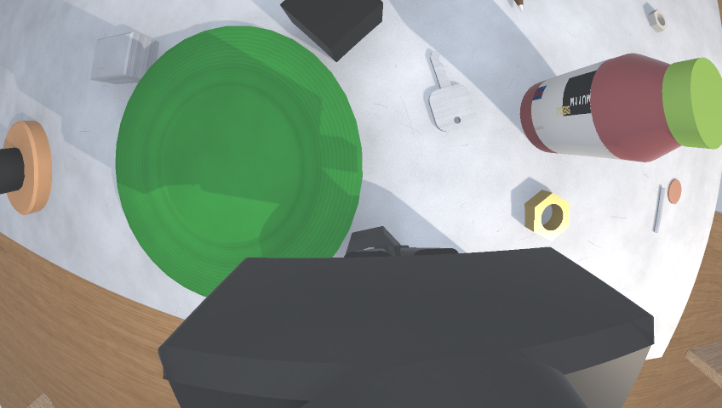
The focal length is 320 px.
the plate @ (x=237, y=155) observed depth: 175 millimeters
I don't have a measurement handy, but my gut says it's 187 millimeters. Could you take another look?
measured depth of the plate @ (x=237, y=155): 175 millimeters
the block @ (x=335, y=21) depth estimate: 138 millimeters
